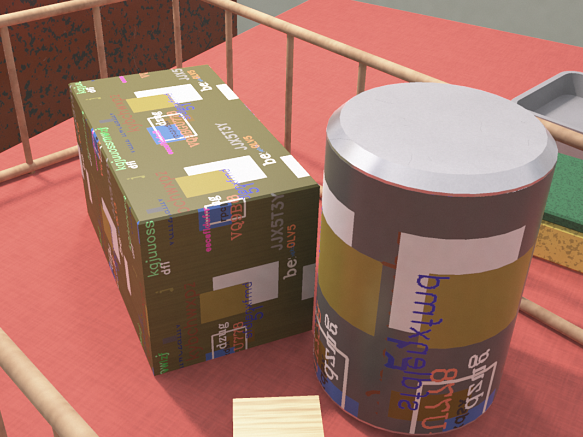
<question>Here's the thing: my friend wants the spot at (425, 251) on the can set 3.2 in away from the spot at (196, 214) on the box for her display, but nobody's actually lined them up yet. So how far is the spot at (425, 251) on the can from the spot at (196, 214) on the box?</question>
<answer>3.3 in.</answer>
